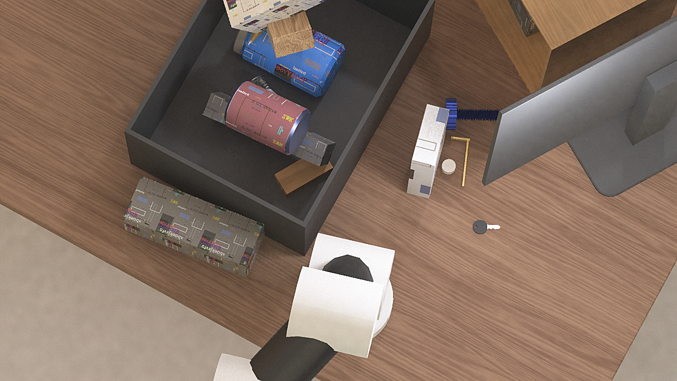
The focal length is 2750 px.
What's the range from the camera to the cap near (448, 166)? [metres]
about 4.15 m
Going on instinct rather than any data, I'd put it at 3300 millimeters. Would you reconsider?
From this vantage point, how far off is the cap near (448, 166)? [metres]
about 4.15 m
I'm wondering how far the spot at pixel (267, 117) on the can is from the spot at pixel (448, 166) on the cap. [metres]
about 0.31 m
